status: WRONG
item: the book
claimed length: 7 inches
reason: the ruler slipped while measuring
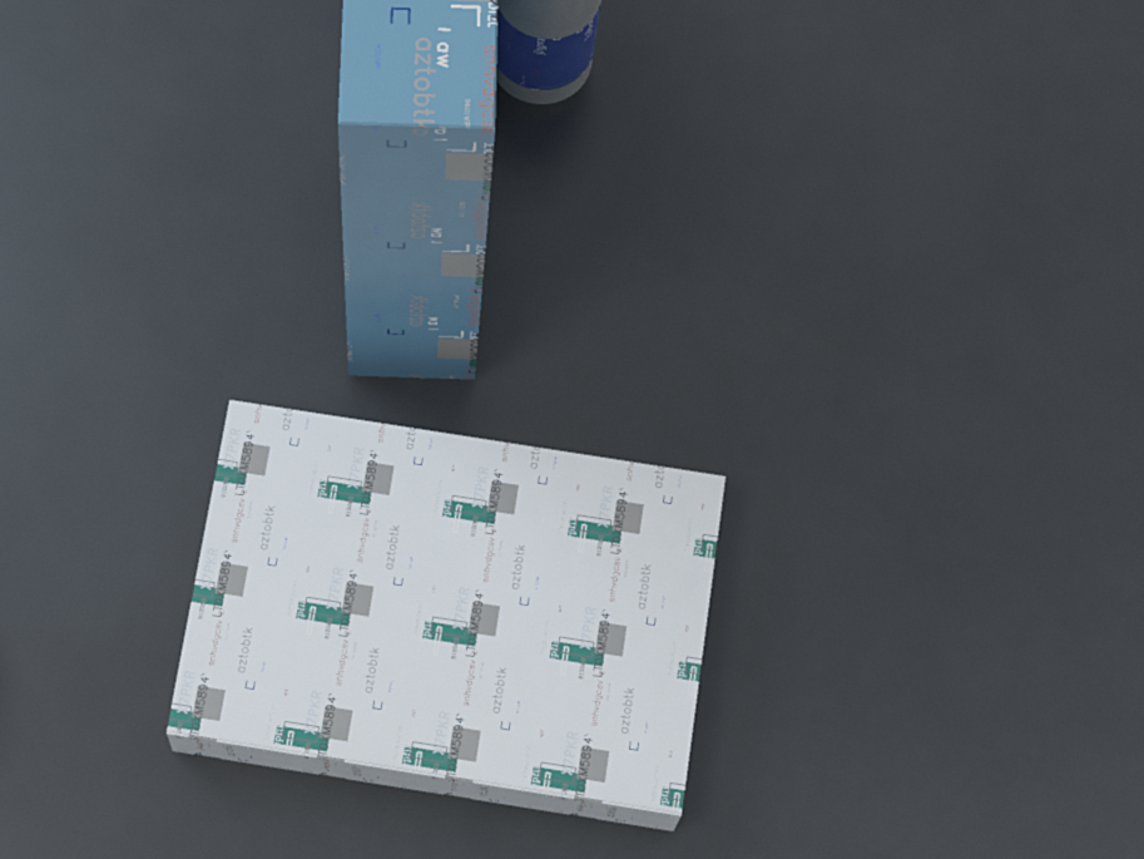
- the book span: 8.3 inches
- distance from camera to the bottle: 49.6 inches
